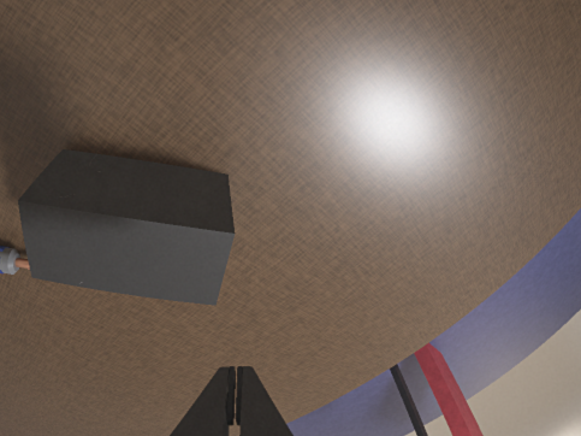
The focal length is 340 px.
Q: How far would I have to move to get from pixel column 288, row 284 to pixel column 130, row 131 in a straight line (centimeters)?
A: 15.9
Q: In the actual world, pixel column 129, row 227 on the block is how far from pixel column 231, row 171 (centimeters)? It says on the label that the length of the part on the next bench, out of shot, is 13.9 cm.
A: 7.6
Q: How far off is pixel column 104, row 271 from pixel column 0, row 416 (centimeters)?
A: 50.7
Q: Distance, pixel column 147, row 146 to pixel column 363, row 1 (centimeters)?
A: 14.4
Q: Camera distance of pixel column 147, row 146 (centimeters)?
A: 17.4
